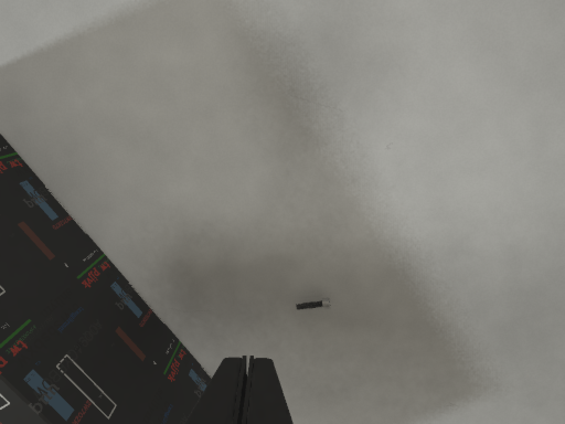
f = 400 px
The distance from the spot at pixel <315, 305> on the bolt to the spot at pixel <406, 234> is 2.5 in.
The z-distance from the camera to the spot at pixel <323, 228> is 8.3 in.
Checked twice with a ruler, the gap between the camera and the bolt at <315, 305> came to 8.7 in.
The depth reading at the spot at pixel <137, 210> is 8.4 in.
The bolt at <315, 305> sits 8.7 in from the camera.
